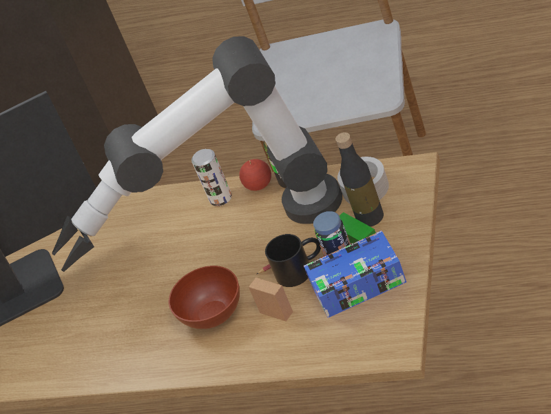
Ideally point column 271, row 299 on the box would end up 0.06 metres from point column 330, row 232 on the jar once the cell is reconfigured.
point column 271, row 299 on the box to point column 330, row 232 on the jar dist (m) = 0.18
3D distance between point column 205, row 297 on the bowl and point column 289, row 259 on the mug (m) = 0.21
